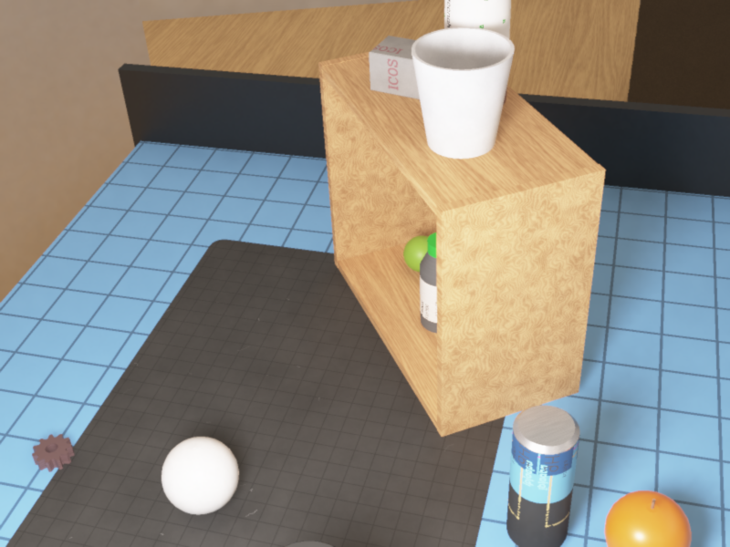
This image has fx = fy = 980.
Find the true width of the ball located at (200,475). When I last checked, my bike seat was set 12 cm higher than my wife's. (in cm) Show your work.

Distance ~ 87.0 cm
Edges: (161, 475), (238, 475)
Size in the image = 238 - 161 = 77 px
Physical size = distance * size in the image / focal length = 87.0 * 77 / 980 = 6.8 cm
